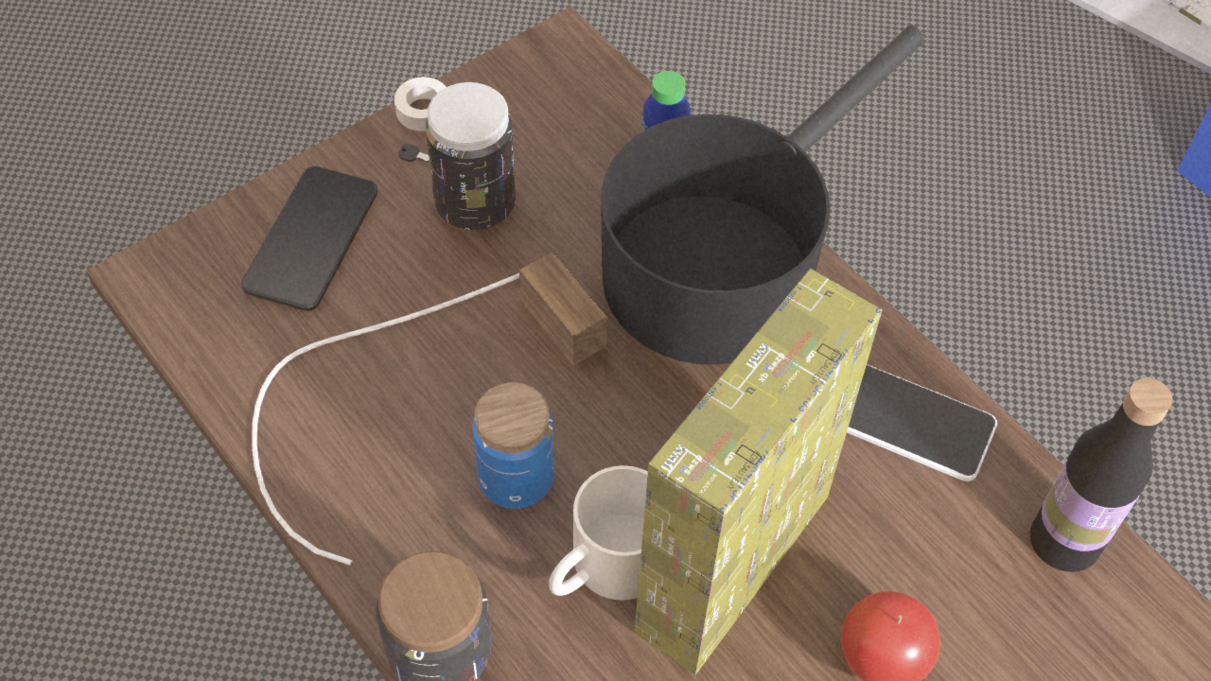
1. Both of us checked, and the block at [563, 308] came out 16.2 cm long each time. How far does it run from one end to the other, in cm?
16.2 cm
